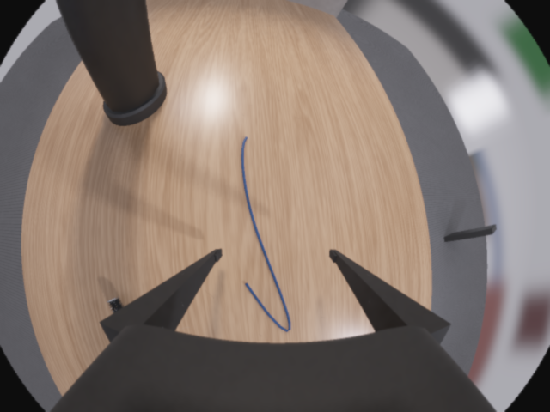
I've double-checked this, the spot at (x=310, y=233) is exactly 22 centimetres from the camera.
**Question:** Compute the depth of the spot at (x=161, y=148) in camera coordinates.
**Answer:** approximately 19.1 centimetres

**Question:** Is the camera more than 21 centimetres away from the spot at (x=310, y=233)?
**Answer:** yes

